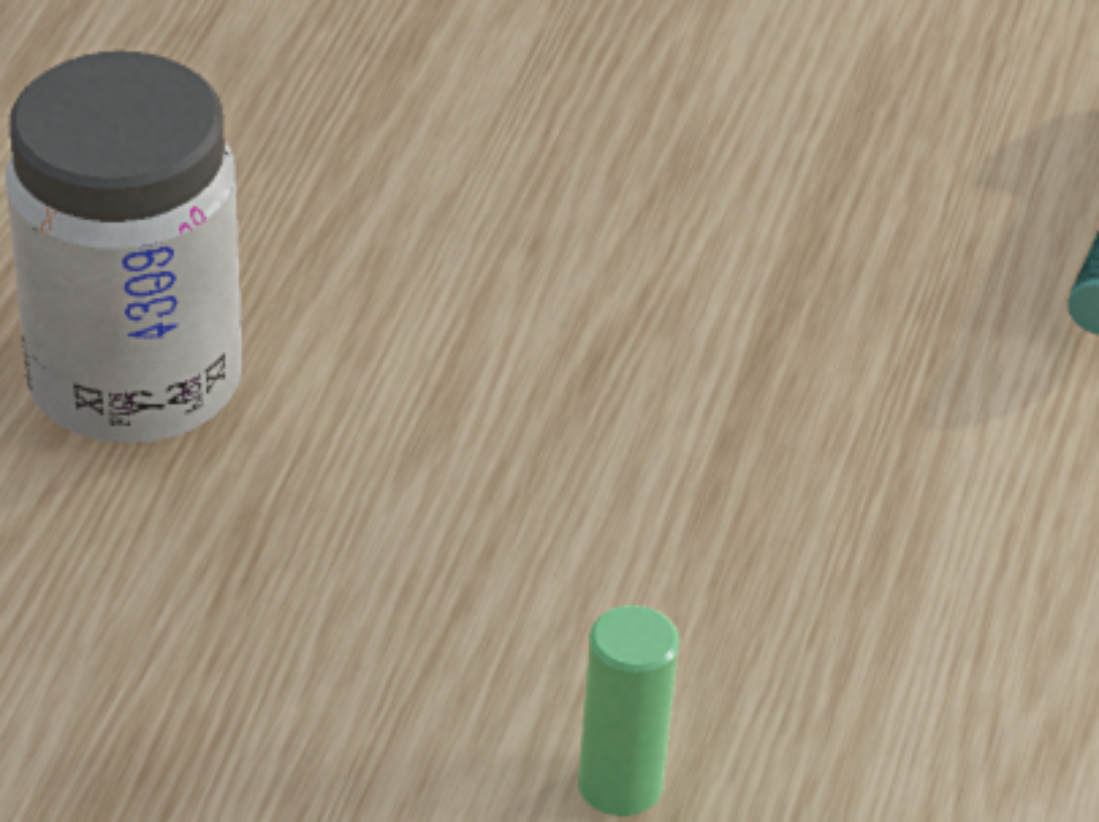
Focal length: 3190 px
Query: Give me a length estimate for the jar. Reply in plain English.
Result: The true length of the jar, not its pixel size, is 0.105 m.
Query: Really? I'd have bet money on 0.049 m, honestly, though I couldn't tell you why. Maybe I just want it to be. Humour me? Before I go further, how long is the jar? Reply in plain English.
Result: The overall length of the jar works out to 0.105 m.
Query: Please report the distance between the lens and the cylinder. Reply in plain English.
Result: Along the camera's viewing axis, the cylinder is 0.766 m out.
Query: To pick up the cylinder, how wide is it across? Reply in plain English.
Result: The width across the cylinder works out to 0.02 m.
